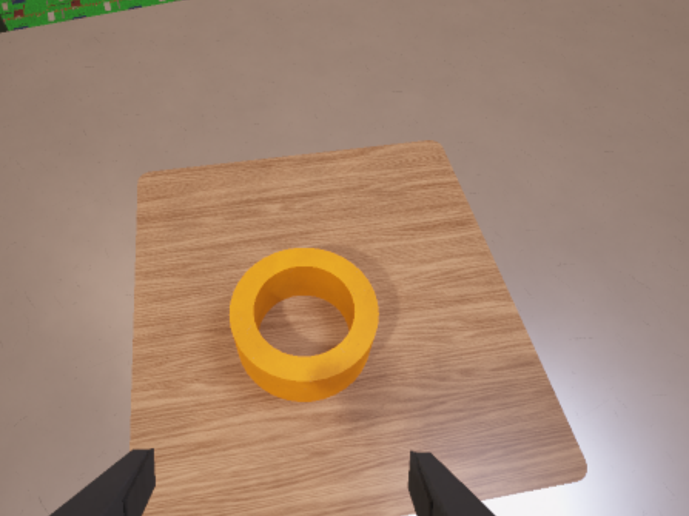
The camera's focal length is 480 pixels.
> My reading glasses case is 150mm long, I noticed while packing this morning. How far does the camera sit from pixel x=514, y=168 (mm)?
521
